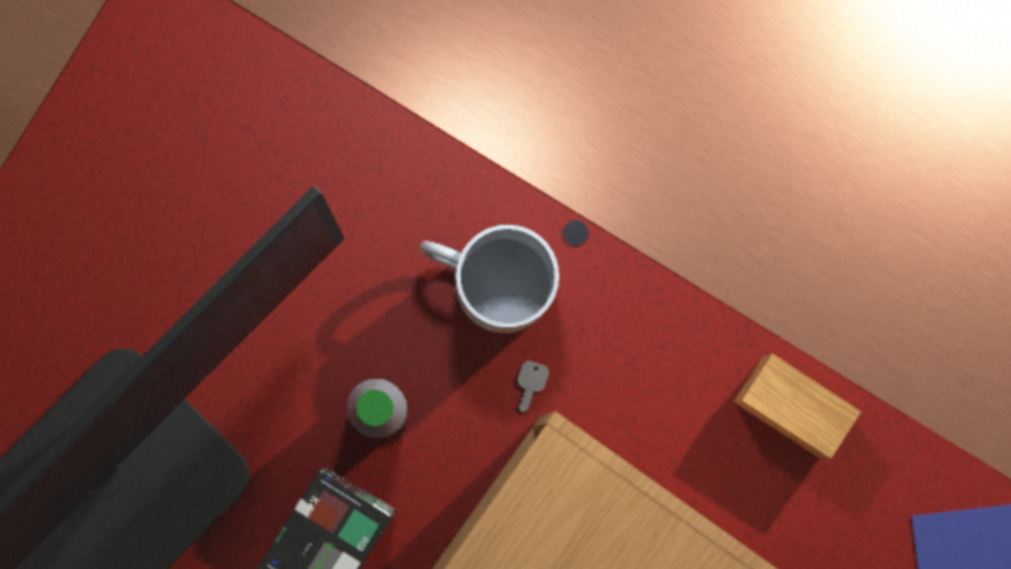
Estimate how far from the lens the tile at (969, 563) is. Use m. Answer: Approximately 2.2 meters.
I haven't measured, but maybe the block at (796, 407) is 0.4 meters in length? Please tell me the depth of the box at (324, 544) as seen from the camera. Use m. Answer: I'd say 2 meters.
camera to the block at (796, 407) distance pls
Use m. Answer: The depth is 2.1 meters.
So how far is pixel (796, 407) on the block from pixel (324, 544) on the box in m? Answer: About 0.4 meters apart.
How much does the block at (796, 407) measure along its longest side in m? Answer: 0.1 meters end to end.
